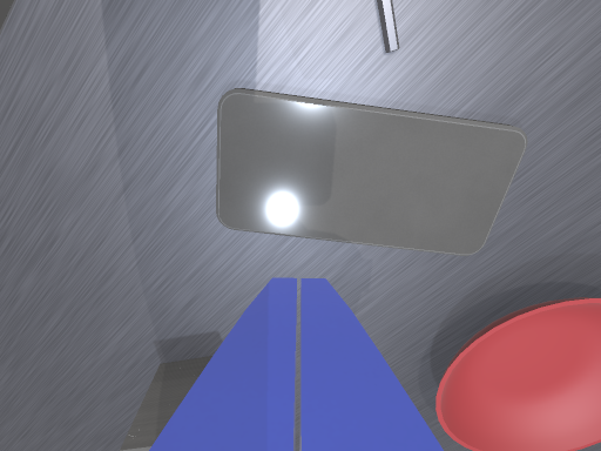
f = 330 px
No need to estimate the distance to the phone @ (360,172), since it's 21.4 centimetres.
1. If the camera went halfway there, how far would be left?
10.7 centimetres
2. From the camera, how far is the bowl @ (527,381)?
30.9 centimetres
